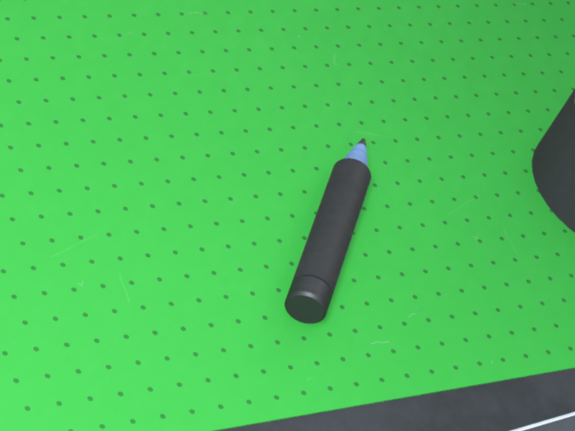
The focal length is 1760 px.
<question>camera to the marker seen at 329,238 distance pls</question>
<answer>Approx. 653 mm</answer>
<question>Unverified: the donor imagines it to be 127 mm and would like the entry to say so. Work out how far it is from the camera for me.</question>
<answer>Approx. 653 mm</answer>
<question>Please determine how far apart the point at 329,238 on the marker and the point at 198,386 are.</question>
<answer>Approx. 85 mm</answer>
